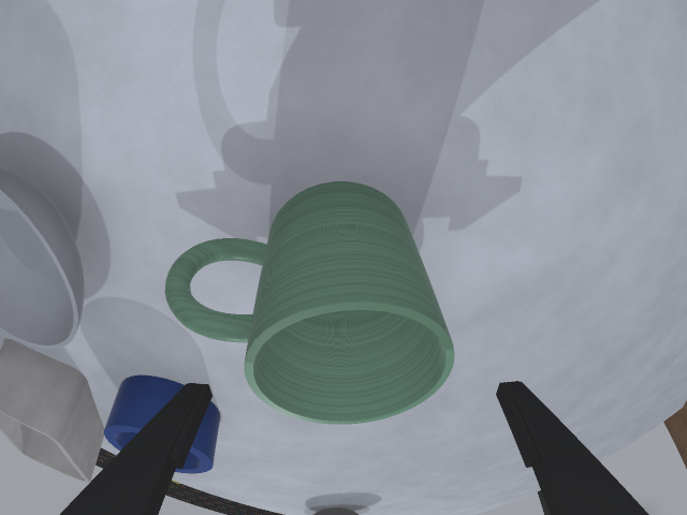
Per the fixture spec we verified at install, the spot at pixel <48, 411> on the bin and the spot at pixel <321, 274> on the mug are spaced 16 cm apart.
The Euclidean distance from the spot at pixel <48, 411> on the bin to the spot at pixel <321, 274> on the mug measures 16 cm.
